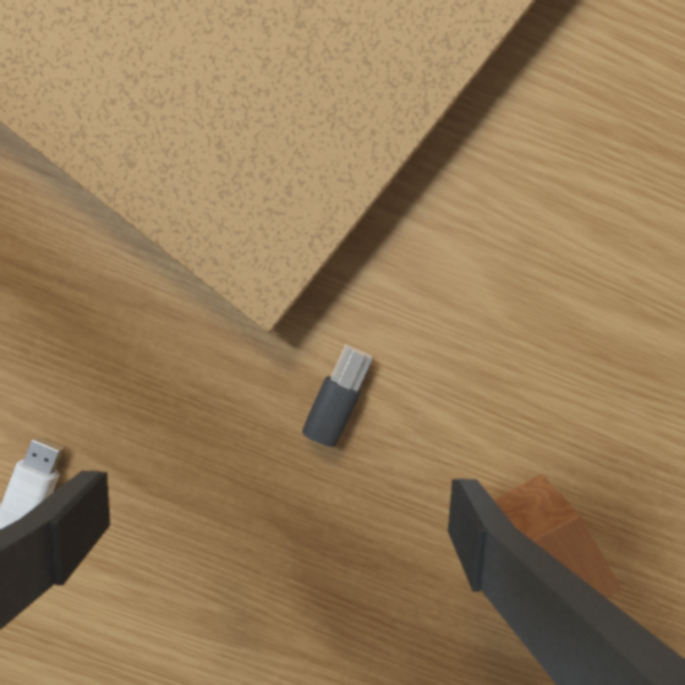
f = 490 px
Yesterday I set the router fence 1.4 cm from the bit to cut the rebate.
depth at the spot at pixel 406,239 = 19.8 cm
